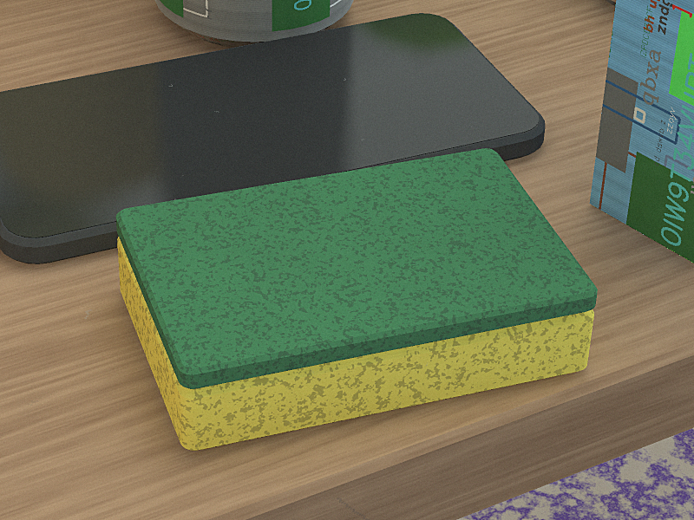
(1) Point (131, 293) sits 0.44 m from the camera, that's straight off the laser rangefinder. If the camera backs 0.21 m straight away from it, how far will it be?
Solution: 0.65 m
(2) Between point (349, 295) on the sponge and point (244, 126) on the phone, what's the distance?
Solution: 0.104 m
